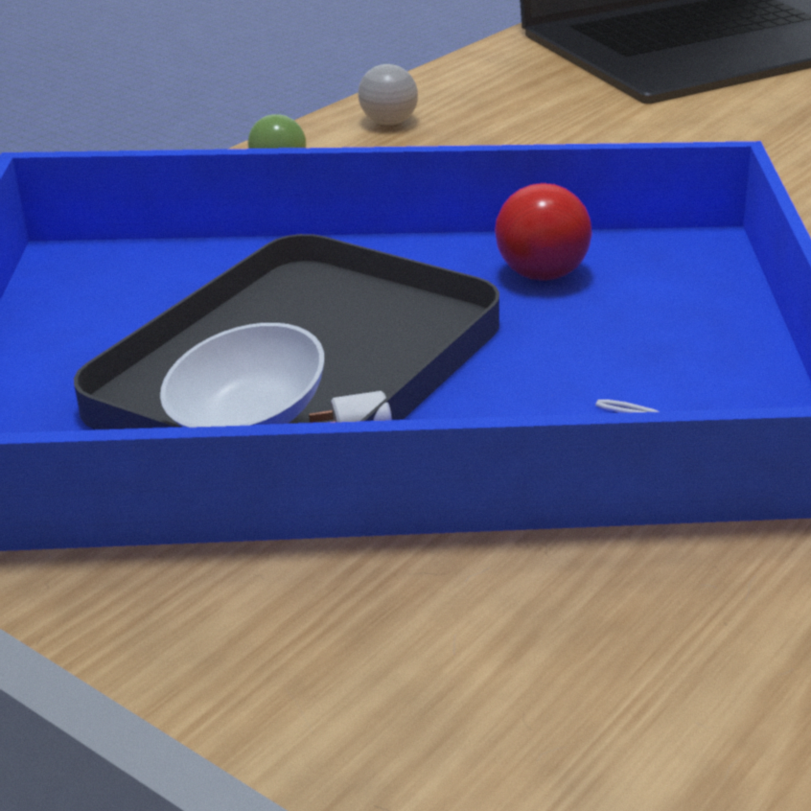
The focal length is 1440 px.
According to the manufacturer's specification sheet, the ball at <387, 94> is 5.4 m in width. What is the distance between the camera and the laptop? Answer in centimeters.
162.2 cm.
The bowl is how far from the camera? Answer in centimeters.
92.6 cm.
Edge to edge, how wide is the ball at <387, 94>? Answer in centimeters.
5.4 m can't be right. It looks like about 5.4 cm.
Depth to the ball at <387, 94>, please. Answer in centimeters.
133.6 cm.
